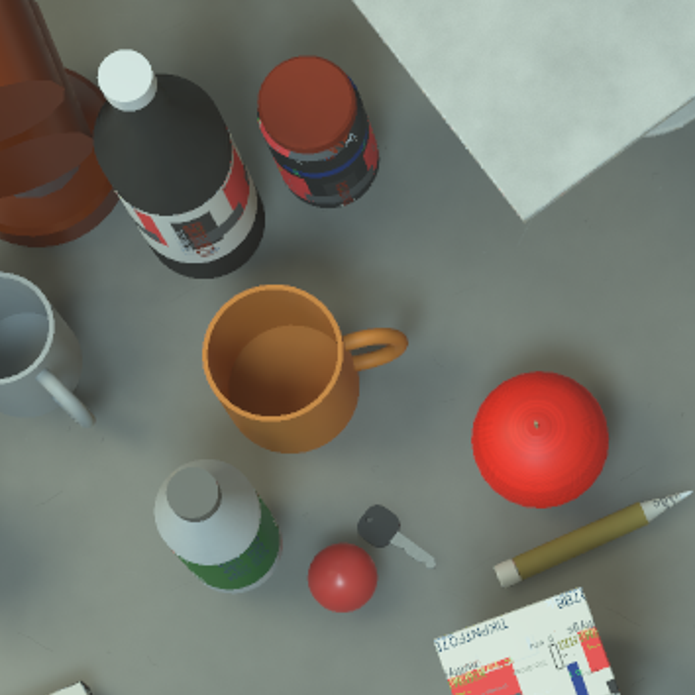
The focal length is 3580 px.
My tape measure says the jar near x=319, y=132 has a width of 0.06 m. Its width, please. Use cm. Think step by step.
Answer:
True span = 6.0 cm, as given
No estimate is needed, so the answer is 6.0 cm.
